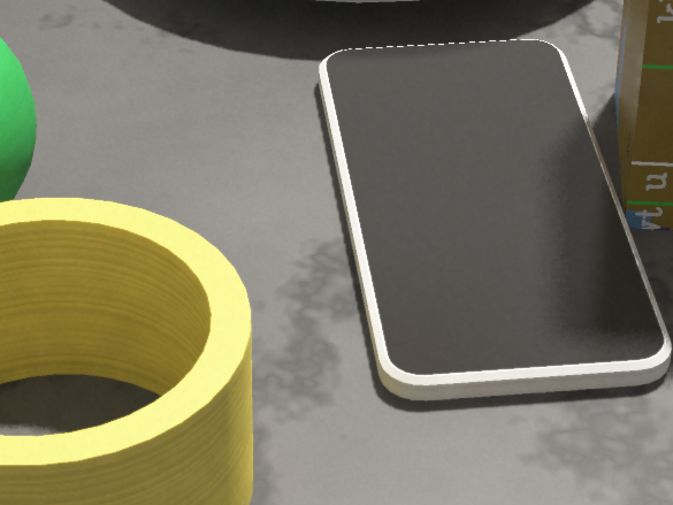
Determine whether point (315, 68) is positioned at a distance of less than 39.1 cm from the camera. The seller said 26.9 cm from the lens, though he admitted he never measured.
No
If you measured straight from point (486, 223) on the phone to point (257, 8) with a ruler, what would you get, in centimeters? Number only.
13.8
